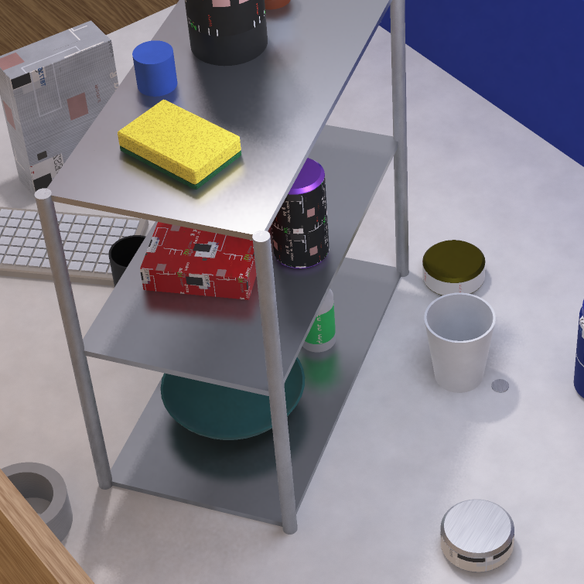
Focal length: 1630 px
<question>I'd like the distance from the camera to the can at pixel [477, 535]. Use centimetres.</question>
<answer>Roughly 186 centimetres</answer>
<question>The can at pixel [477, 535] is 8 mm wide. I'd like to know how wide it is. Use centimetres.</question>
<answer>That 8 mm doesn't fit this picture. I'd estimate 8 centimetres.</answer>
